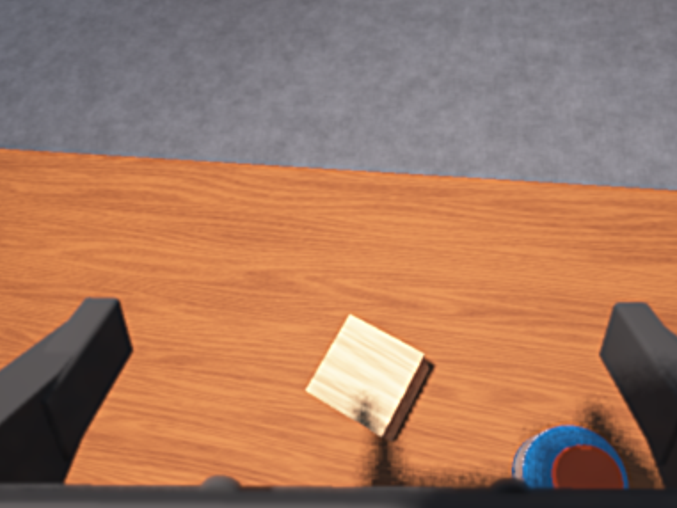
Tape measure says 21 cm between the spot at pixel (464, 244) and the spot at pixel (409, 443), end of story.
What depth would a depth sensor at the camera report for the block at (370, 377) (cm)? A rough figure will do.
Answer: About 44 cm
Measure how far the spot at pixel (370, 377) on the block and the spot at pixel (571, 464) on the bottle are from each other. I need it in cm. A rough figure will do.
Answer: About 17 cm
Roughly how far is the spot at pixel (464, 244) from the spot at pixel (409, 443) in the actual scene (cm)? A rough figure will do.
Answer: 21 cm
